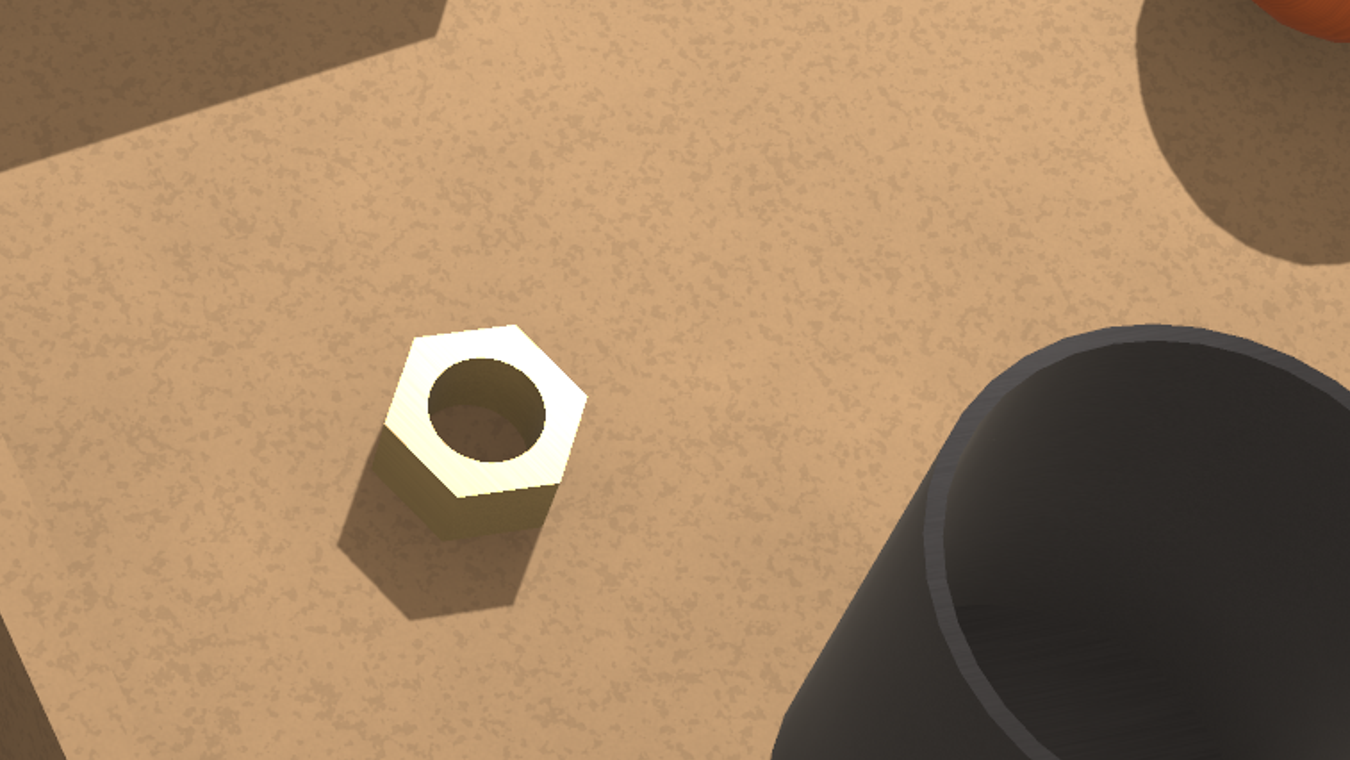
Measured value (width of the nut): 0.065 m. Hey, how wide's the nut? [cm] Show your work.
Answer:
Actual span ≈ 6.5 cm (from the question)
So the width is 6.5 cm.
